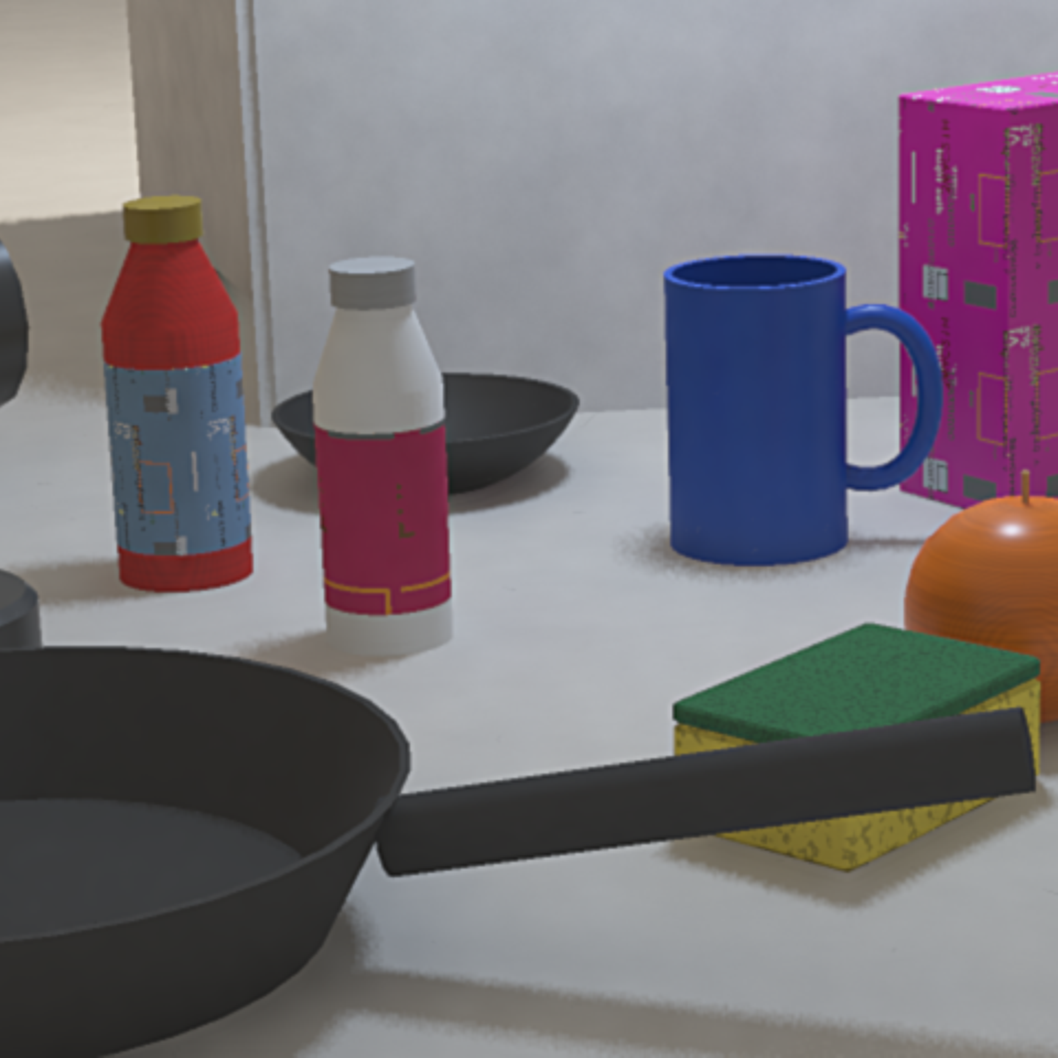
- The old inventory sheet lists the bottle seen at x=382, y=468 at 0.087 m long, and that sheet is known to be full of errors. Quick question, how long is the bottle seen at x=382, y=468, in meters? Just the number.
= 0.14
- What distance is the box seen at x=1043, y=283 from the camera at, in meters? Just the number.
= 1.213
